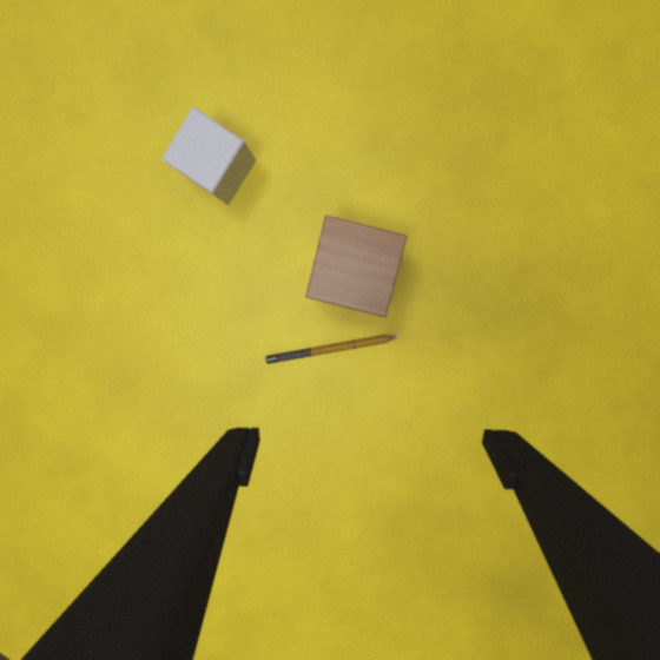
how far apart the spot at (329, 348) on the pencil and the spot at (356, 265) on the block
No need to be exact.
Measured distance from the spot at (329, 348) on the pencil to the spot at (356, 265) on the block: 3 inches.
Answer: 3 inches
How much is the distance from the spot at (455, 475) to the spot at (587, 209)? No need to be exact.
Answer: 9 inches
